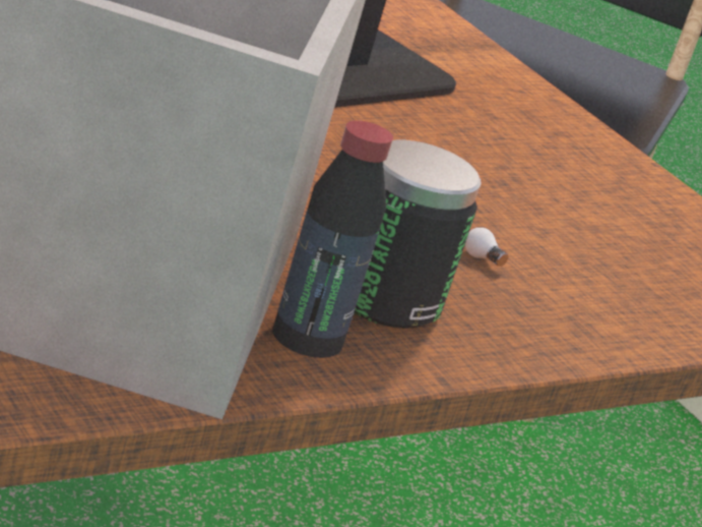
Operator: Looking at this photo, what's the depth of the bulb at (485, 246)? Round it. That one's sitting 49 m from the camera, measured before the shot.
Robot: 49 m can't be right. It looks like about 49 in.
